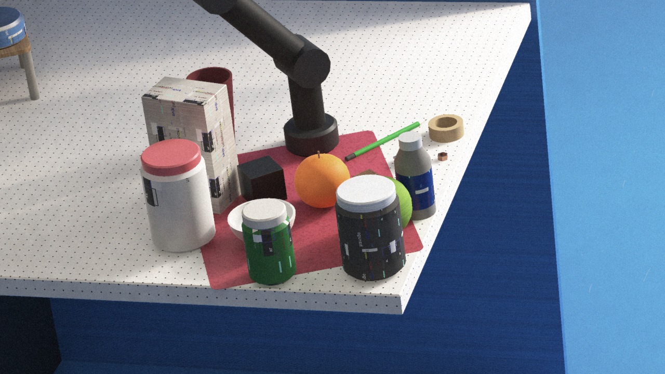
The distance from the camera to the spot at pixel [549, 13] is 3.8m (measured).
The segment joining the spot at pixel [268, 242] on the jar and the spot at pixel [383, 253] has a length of 0.1m.
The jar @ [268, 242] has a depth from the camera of 2.1m.
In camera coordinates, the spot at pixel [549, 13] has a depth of 3.8m.
